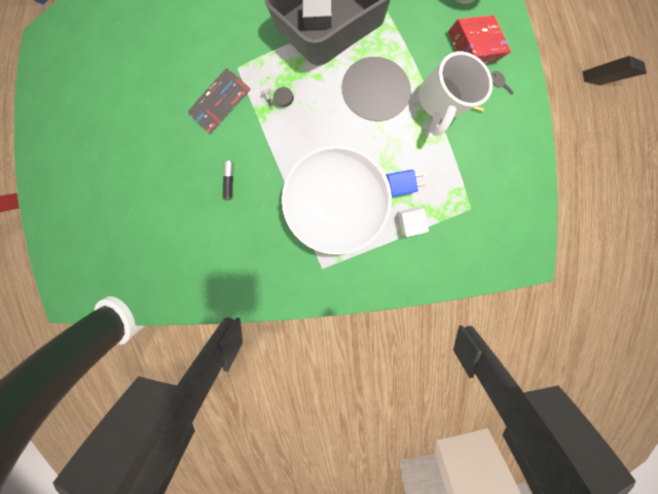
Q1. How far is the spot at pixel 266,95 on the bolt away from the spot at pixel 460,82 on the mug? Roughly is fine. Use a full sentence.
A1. A straight line from the spot at pixel 266,95 on the bolt to the spot at pixel 460,82 on the mug would be 26 centimetres long.

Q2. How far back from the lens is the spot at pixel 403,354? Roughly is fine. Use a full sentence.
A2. The z-distance from the camera to the spot at pixel 403,354 is 141 centimetres.

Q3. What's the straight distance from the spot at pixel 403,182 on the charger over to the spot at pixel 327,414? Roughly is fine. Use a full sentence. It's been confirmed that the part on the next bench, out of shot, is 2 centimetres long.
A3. The distance from the spot at pixel 403,182 on the charger to the spot at pixel 327,414 is 153 centimetres.

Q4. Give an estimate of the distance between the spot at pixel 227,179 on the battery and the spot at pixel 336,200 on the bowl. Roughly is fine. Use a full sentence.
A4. Taking depth into account, the spot at pixel 227,179 on the battery and the spot at pixel 336,200 on the bowl are 15 centimetres apart.

